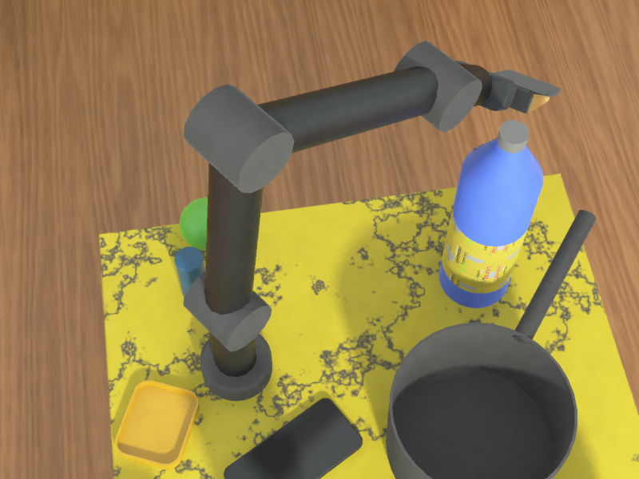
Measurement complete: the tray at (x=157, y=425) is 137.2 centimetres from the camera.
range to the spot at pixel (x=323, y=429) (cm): 136.4
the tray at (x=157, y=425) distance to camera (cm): 137.2
